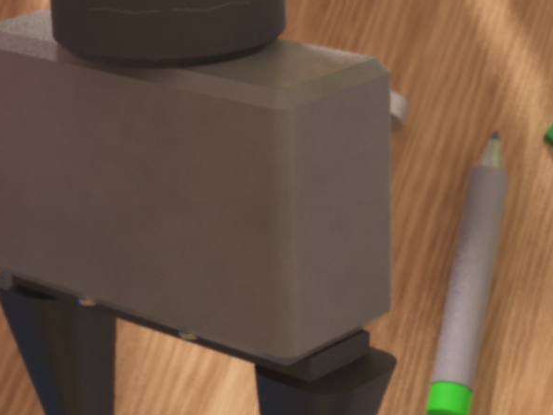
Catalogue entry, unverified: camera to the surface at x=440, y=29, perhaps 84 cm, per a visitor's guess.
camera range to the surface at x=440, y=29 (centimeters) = 76
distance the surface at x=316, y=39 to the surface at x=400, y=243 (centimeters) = 9
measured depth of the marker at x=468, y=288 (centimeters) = 70.2
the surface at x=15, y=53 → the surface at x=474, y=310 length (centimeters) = 28.1
